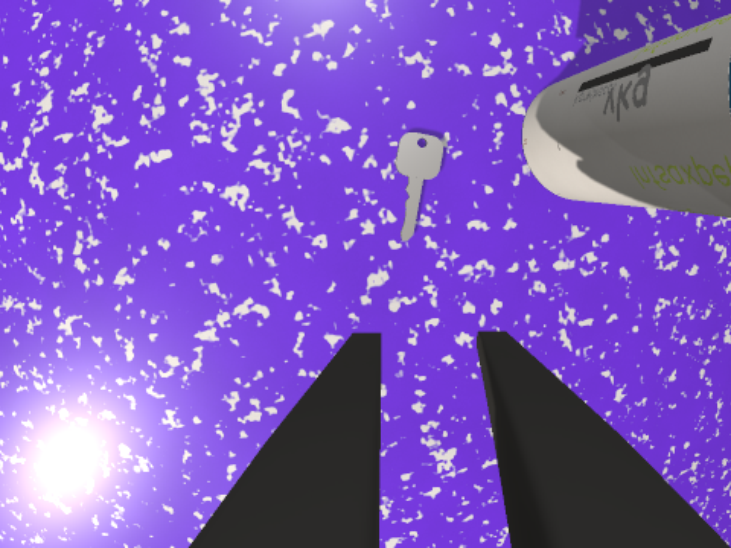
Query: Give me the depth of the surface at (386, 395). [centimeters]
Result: 22.2 centimeters
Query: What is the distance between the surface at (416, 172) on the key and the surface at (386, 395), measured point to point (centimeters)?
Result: 9.8 centimeters
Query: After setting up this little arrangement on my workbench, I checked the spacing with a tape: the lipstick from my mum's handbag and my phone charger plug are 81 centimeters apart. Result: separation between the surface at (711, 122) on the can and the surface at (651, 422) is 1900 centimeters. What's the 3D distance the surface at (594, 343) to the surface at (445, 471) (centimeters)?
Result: 9.5 centimeters
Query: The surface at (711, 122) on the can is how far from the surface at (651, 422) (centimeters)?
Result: It looks closer to 20.3 centimeters, so I'd double-check that 1900 centimeters.
